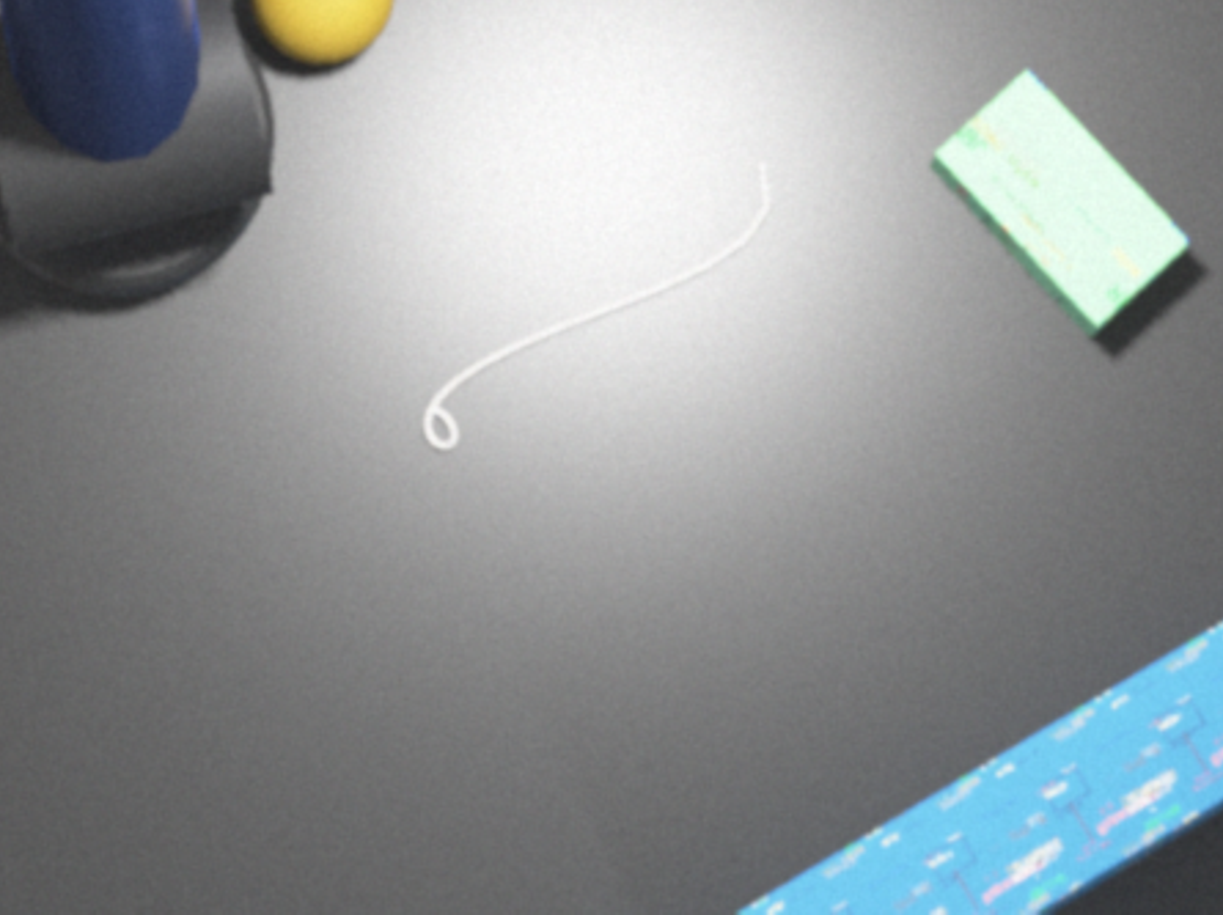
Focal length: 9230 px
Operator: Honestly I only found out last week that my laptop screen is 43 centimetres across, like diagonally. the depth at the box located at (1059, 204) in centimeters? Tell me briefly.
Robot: 376 centimetres.
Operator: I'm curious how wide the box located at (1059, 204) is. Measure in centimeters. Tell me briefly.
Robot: Something like 6 centimetres.
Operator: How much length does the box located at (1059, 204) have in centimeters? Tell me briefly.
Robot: About 10 centimetres, I think.
